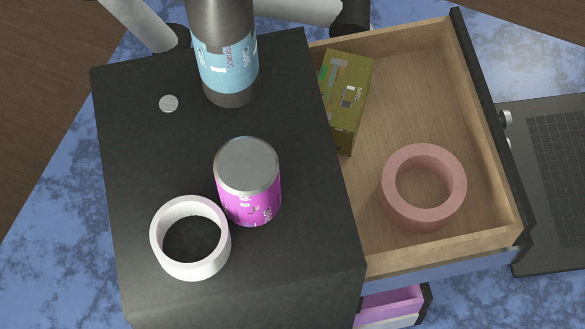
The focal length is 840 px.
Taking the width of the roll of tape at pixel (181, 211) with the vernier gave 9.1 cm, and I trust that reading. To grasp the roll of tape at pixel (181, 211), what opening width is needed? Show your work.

Real size ≈ 9.1 cm (your figure)
So the width is 9.1 cm.
